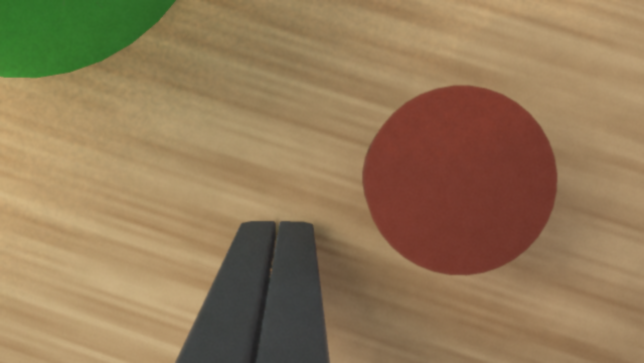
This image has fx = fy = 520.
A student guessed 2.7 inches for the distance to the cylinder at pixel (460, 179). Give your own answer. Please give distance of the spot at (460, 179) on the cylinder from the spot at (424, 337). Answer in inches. Roughly 1.8 inches.
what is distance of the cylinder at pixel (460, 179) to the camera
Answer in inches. It's about 3.4 inches away.
